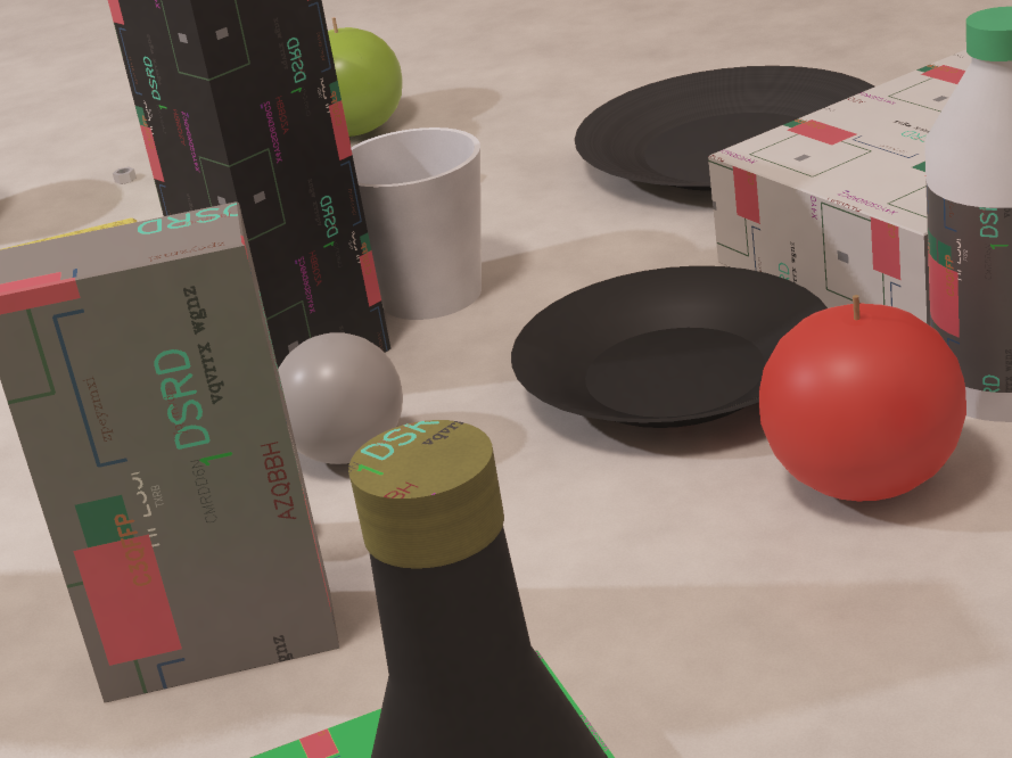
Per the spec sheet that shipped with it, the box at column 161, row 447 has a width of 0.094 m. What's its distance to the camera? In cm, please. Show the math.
Actual size ~ 9.4 cm (from the question)
Opposite edges: (33, 480), (289, 420)
Size in the image = sqrt((289 - 33)**2 + (480 - 420)**2) = 263 px
Focal length ~ 1750 px
Depth = focal length * actual size / size in the image = 1750 * 9.4 / 263 = 62.5 cm
